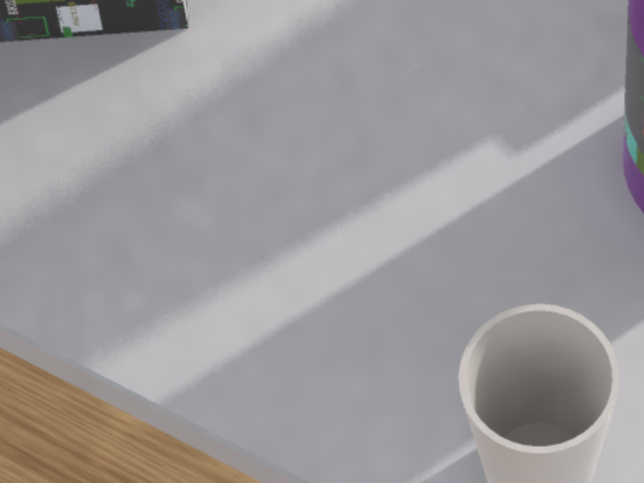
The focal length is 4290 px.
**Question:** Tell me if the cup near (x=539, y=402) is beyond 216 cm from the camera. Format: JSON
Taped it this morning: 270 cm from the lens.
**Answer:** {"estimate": true}

